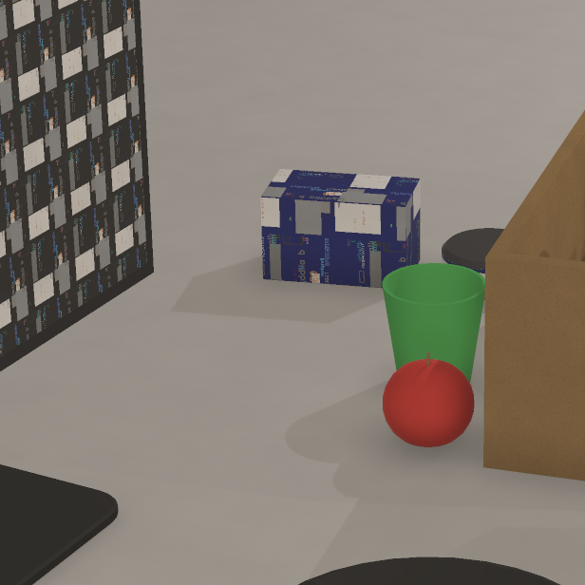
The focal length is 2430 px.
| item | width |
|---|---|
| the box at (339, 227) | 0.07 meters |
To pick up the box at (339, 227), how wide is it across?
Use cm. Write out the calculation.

Real size: about 7.0 cm (as stated)
So the width is 7.0 cm.
